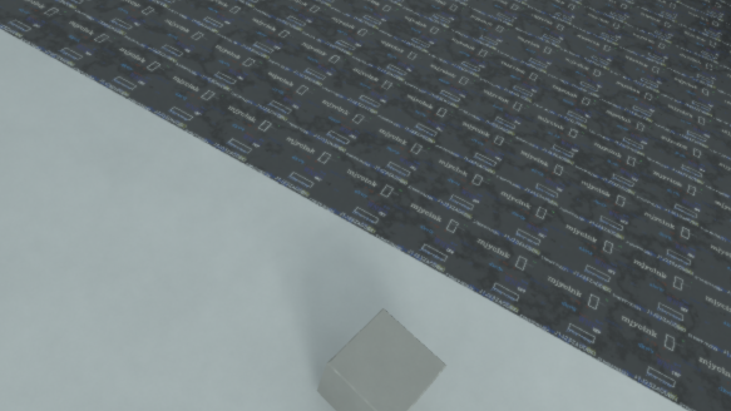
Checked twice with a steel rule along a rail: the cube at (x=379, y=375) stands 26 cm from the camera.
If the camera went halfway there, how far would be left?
That would be 13 cm.
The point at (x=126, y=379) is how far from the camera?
27.8 cm.
